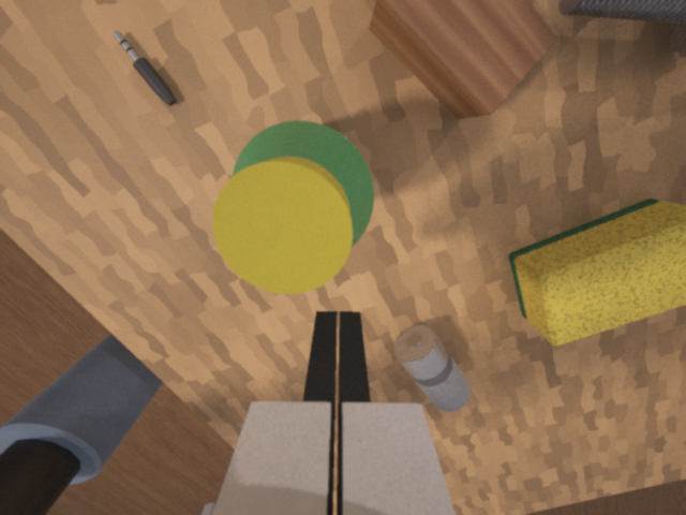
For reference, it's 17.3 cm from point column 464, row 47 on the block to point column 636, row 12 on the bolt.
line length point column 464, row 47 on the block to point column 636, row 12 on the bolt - 17.3 cm
